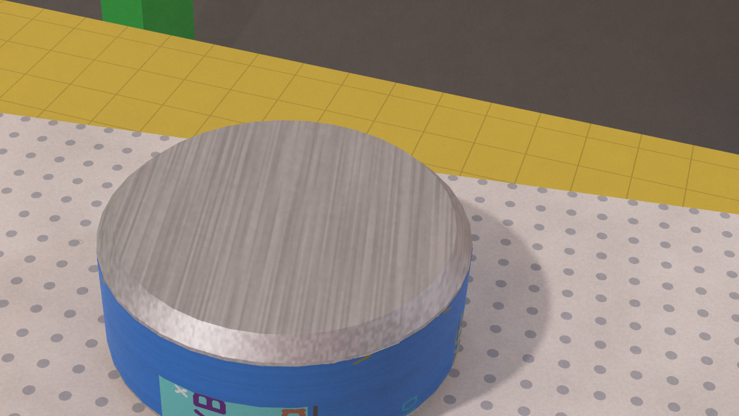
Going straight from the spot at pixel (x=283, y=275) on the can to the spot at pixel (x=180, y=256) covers 0.02 metres.
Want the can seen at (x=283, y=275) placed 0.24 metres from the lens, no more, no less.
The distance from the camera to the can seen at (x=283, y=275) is 0.25 metres.
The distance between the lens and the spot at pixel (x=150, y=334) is 0.24 metres.
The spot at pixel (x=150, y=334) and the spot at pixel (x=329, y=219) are 0.05 metres apart.
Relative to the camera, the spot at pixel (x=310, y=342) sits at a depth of 0.24 metres.
